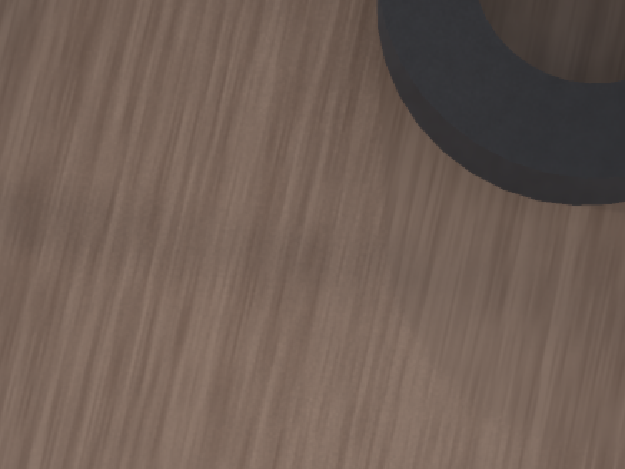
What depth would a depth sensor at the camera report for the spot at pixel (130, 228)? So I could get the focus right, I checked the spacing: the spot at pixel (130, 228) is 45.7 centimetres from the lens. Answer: 45.7 centimetres
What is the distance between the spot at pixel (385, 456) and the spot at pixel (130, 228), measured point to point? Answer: around 6.2 centimetres
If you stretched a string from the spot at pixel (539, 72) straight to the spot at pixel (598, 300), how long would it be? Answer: around 4.6 centimetres
